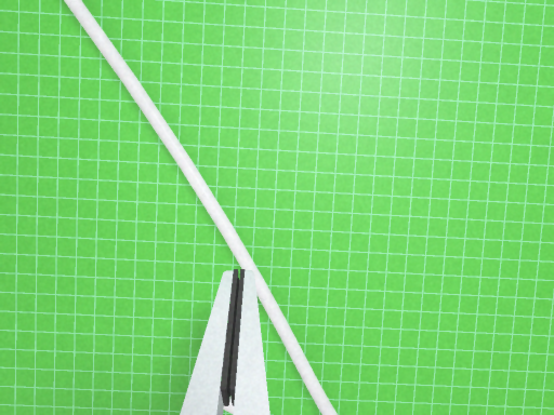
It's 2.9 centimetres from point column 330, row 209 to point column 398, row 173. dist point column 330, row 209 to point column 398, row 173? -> 2.9 centimetres.
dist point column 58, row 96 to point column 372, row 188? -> ~12.1 centimetres.
